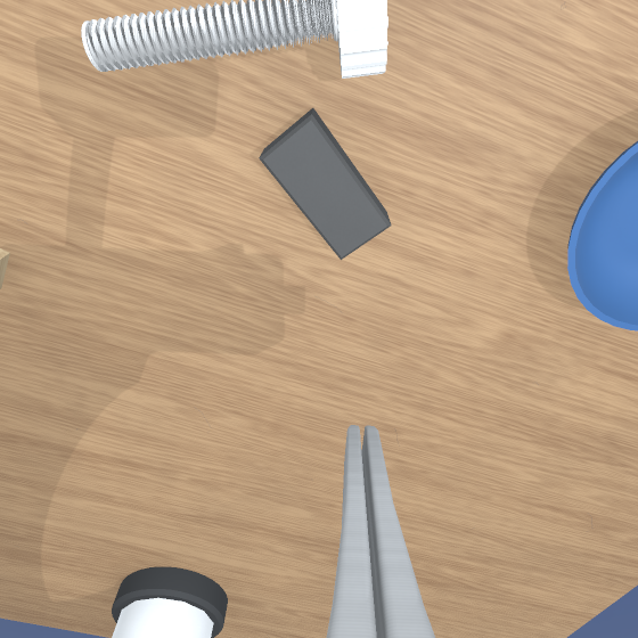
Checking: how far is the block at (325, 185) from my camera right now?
18.3 cm.
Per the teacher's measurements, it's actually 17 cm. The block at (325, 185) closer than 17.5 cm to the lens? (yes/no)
Yes.
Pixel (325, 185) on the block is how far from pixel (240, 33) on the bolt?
5.4 cm.
